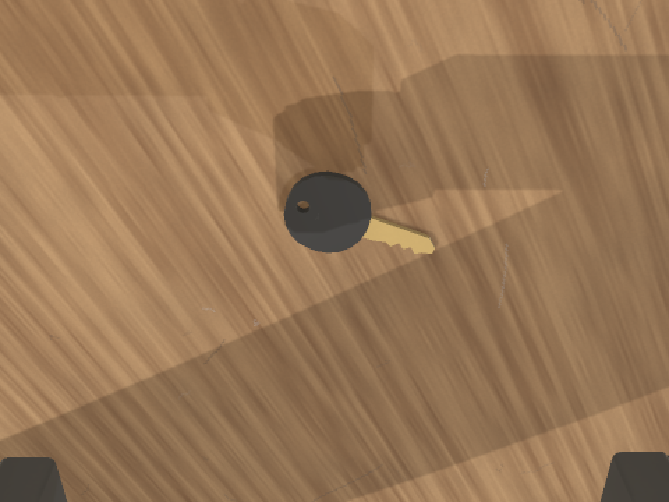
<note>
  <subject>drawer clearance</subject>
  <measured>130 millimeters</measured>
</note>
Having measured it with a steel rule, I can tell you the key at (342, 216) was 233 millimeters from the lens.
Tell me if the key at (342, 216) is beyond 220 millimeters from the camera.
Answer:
yes
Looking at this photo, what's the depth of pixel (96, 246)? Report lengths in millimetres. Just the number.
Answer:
244
